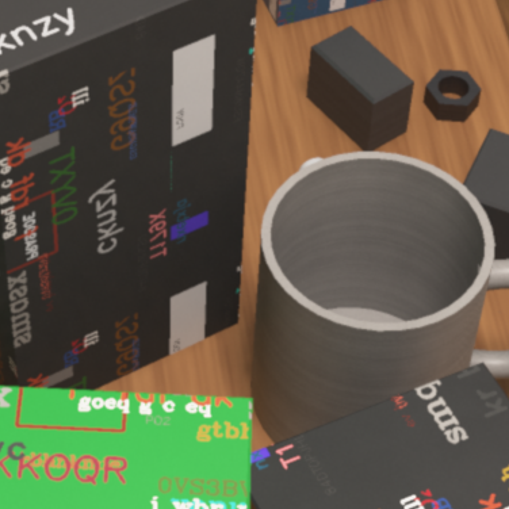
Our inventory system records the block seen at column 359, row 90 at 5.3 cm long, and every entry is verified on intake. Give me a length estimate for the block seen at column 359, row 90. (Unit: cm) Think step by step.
Real span: about 5.3 cm (your figure)
There's nothing to calculate: the length is 5.3 cm.
